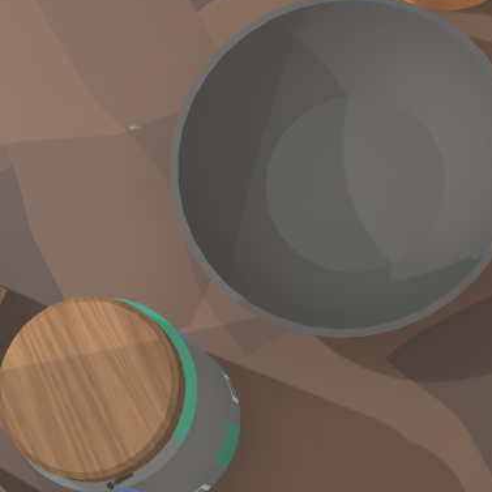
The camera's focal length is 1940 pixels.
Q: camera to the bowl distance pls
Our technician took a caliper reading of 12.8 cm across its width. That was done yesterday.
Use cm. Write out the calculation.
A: Real size = 12.8 cm (from the question)
Endpoints: (222, 289), (470, 41)
Apparent size = √((470 - 222)² + (289 - 41)²) = 351 px
Depth = focal length · real size / apparent size = 1940 · 12.8 / 351 = 70.7 cm
